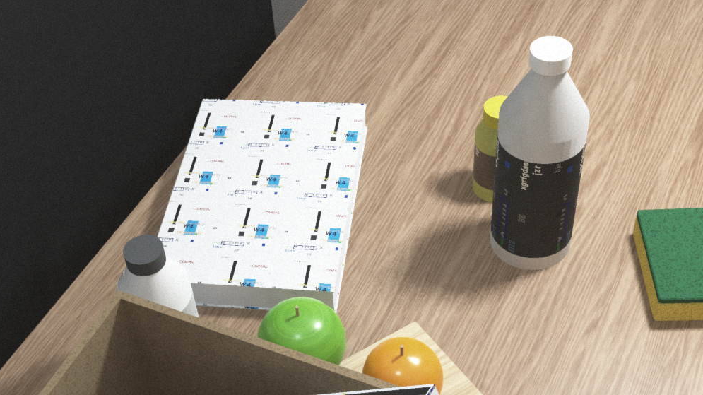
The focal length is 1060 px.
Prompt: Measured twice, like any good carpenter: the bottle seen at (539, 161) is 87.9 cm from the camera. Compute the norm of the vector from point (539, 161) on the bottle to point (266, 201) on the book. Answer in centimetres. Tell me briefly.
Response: It comes to 27.3 cm.

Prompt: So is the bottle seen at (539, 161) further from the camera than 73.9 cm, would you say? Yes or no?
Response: Yes

